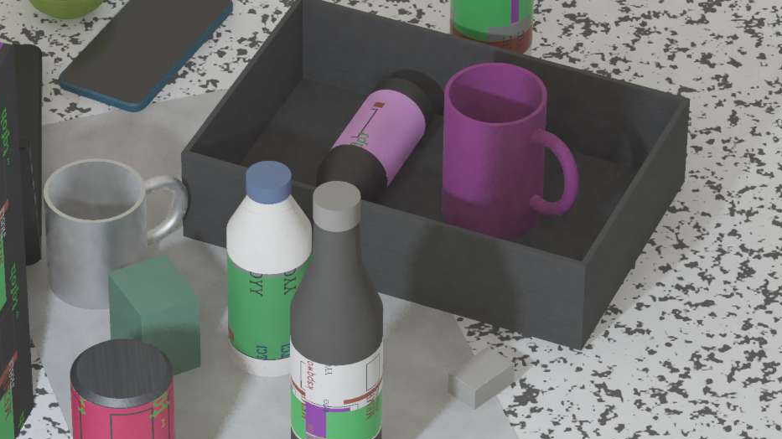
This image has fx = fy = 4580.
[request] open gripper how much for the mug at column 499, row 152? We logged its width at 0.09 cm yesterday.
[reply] Roughly 0.09 metres. The 0.09 cm figure must have the wrong number or unit.
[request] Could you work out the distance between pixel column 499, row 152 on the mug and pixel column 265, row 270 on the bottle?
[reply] 0.21 metres
